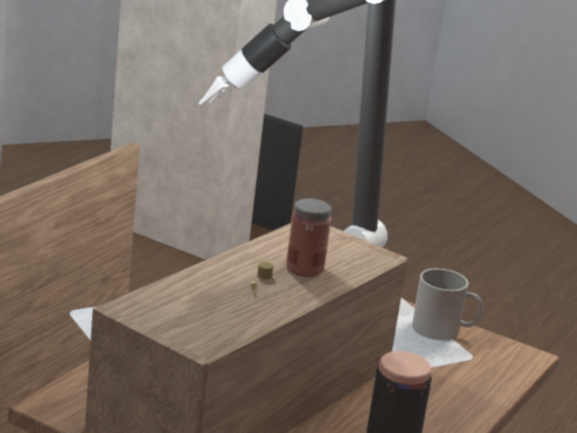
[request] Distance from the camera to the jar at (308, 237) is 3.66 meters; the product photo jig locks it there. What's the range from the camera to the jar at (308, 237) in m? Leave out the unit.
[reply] 3.66
